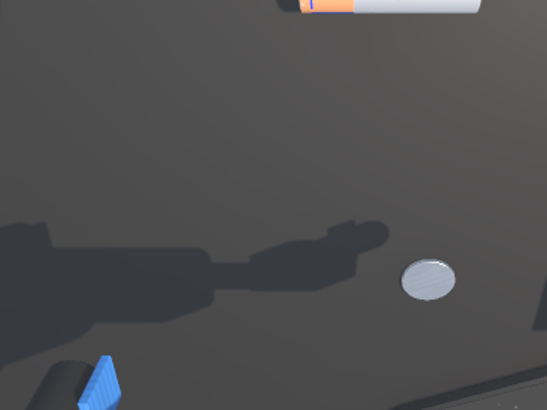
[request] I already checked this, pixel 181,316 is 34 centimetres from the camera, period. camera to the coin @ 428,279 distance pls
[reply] 29.9 centimetres.
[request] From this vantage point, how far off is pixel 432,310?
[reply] The camera is 31.6 centimetres from pixel 432,310.
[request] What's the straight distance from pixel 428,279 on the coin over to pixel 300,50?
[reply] Straight line: 13.3 centimetres.
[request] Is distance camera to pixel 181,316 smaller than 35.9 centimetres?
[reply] Yes.
